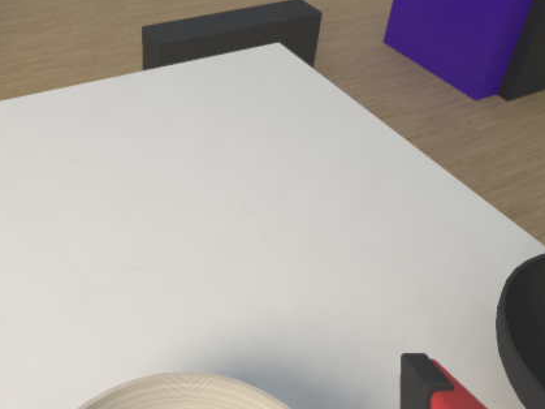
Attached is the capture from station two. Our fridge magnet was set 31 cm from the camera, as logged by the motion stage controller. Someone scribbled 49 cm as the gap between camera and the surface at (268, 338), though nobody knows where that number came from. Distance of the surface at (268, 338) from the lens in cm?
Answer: 47.3 centimeters
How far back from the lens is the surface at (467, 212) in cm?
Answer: 61.2 centimeters
